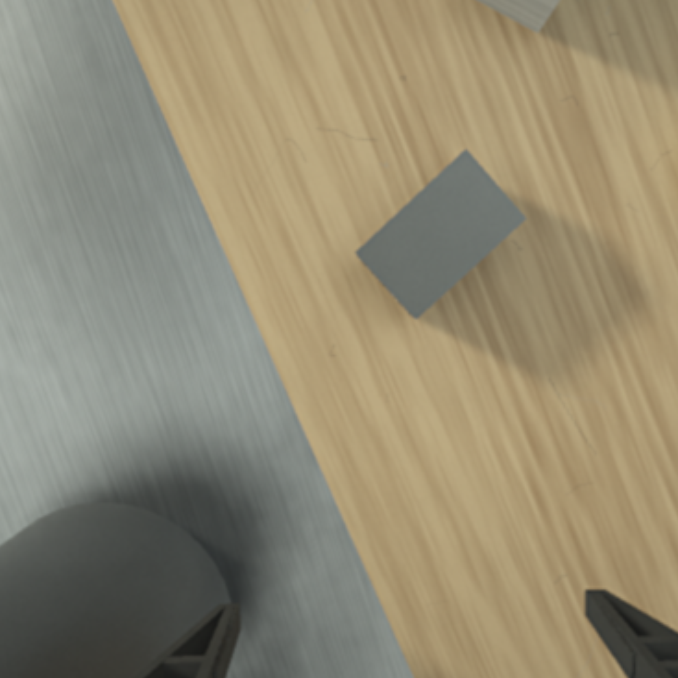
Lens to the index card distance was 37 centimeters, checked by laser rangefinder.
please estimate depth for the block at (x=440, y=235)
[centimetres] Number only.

18.3

